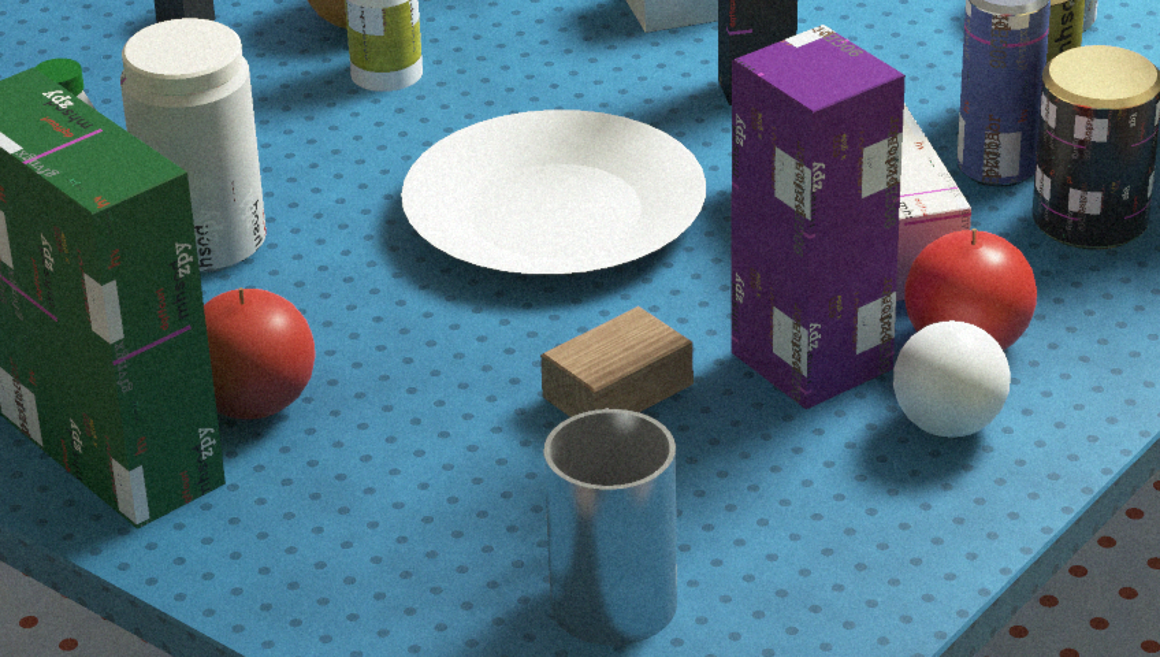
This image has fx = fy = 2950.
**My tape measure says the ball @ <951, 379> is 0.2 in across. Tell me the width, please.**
About 0.2 feet, going by the photo. Is 0.2 in a typo?

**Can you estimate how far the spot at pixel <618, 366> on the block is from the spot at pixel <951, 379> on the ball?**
Approximately 0.6 feet

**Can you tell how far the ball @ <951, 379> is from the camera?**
Approximately 5.5 feet

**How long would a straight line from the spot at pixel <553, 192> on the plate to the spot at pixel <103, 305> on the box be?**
Approximately 1.4 feet

